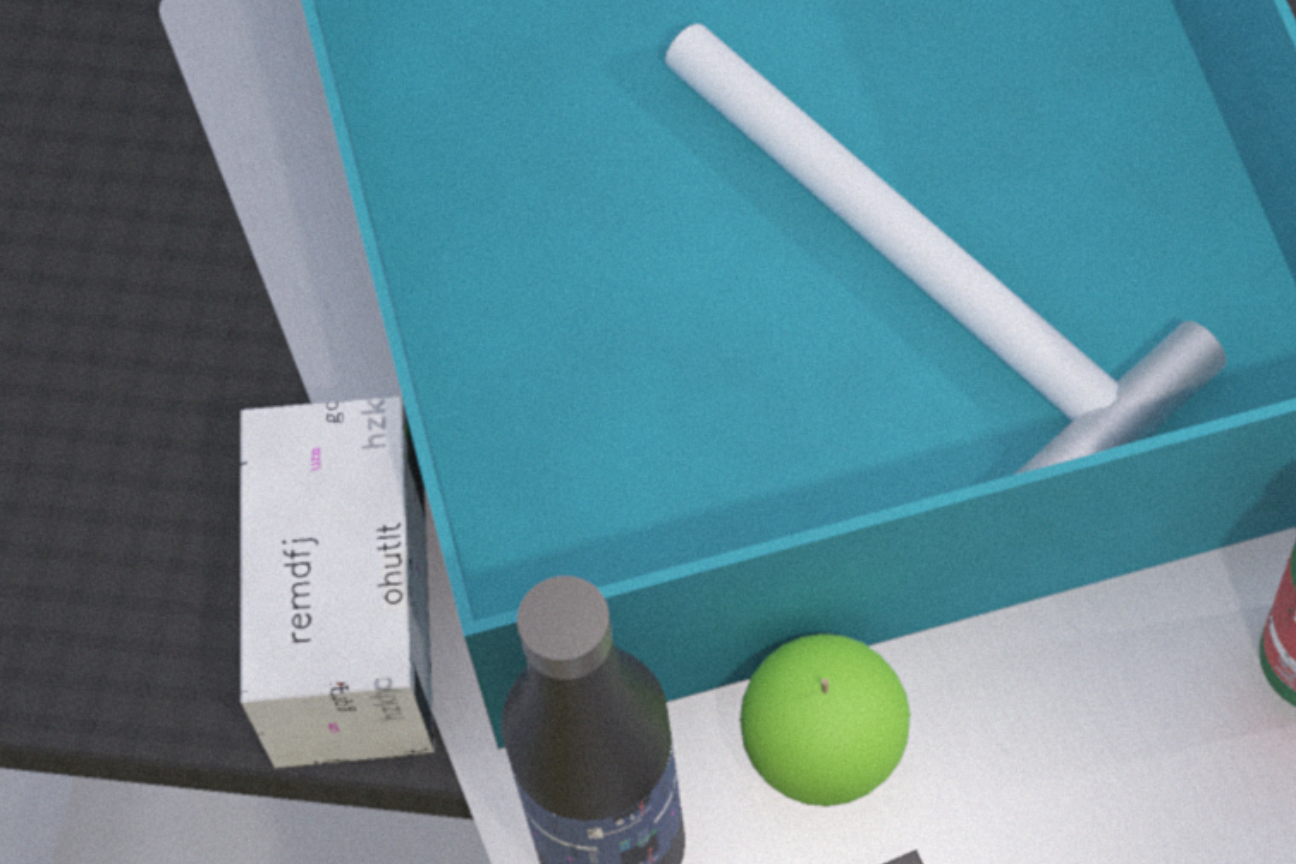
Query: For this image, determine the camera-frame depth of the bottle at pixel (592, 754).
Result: Measured from the camera, the bottle at pixel (592, 754) is 94.5 centimeters away.
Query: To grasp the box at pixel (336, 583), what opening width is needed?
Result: For the box at pixel (336, 583), the width is 7.4 centimeters.
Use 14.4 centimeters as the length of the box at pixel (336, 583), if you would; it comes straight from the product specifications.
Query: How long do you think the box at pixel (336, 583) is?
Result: The true length of the box at pixel (336, 583), not its pixel size, is 14.4 centimeters.
